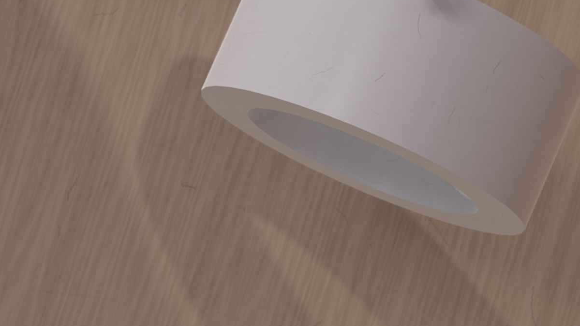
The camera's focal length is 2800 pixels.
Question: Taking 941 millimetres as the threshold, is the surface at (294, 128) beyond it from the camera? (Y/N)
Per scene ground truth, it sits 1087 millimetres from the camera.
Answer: Y

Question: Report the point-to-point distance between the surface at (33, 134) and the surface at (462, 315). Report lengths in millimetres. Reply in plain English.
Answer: Measured in 3D, the distance from the surface at (33, 134) to the surface at (462, 315) is 207 millimetres.

